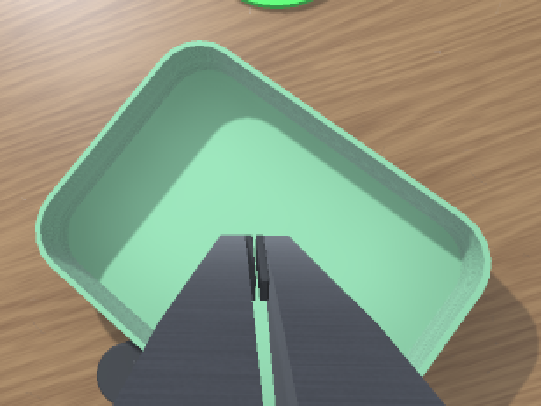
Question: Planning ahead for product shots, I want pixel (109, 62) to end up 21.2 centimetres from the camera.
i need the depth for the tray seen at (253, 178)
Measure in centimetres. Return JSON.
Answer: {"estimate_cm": 28}

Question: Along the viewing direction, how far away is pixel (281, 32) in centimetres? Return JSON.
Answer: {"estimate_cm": 29.3}

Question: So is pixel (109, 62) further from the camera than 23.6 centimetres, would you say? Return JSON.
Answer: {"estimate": true}

